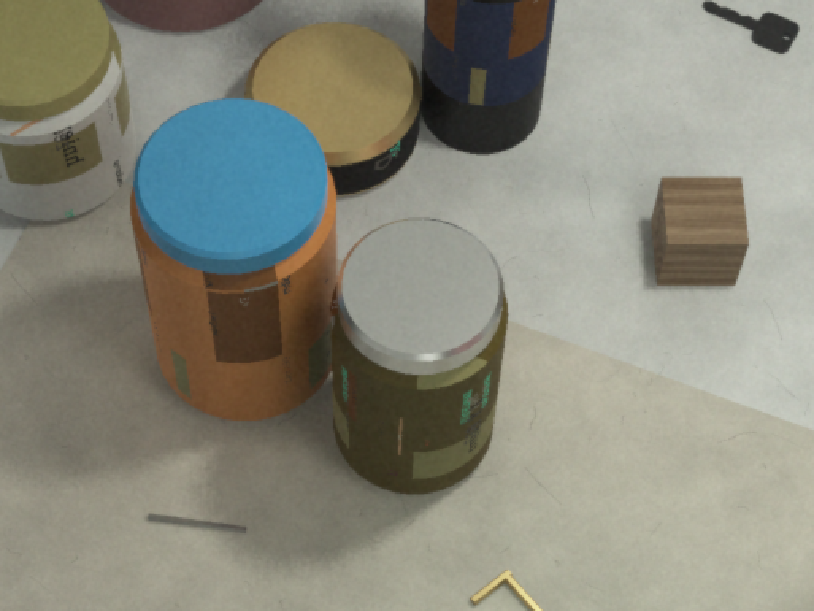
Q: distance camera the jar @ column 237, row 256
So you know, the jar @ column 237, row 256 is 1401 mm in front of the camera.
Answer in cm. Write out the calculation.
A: Depth = 140.1 cm, as given
There's nothing to calculate: the depth is 140.1 cm.
